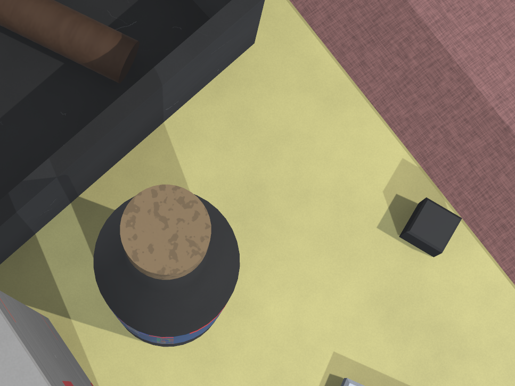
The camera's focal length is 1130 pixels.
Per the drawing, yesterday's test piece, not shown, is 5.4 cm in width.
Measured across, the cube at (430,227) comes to 2.3 cm.
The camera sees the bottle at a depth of 37 cm.
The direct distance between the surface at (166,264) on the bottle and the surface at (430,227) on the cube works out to 25.3 cm.
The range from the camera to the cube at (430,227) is 58.4 cm.
